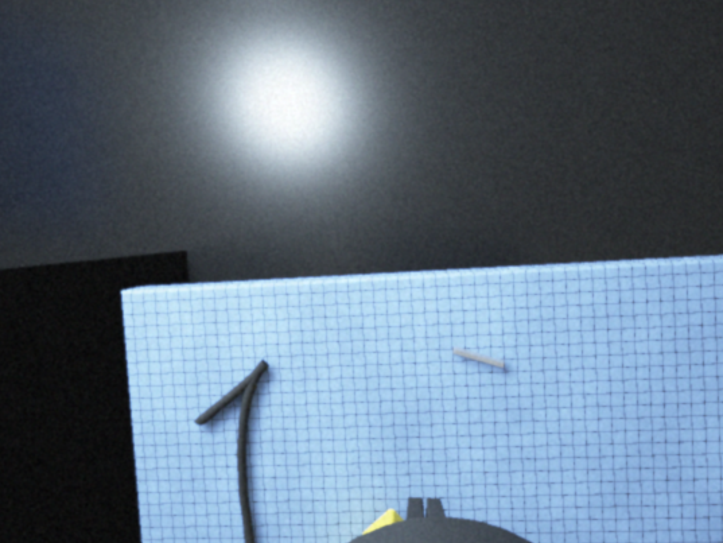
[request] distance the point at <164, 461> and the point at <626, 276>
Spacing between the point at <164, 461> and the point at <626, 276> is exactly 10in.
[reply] 10in
